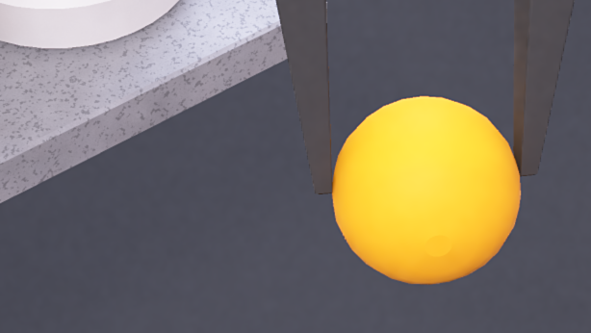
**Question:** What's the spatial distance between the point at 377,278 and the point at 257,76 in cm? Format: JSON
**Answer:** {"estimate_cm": 30.1}

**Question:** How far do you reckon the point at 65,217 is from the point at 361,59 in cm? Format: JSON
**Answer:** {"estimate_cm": 35.9}

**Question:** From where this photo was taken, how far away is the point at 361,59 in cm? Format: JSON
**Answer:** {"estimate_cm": 206.1}

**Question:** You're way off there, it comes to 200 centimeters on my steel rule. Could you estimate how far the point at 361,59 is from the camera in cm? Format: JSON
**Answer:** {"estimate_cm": 200}

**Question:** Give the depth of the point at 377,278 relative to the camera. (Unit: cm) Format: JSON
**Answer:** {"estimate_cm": 178.8}

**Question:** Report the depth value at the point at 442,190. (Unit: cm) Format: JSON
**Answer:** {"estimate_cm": 65.8}

